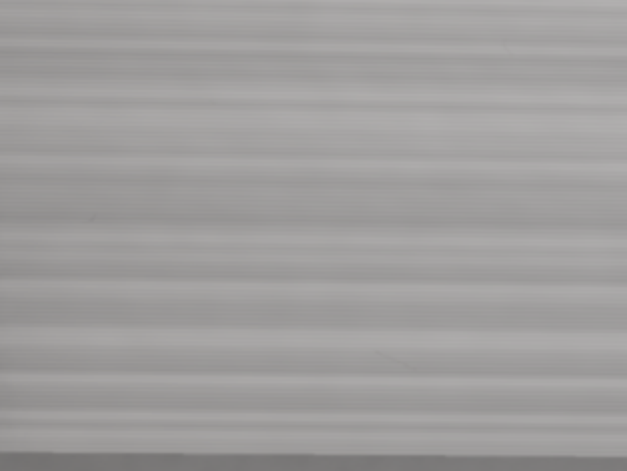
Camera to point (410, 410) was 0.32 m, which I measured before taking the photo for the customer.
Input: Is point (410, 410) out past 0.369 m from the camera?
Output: no
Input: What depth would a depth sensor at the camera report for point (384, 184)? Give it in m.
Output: approximately 0.313 m
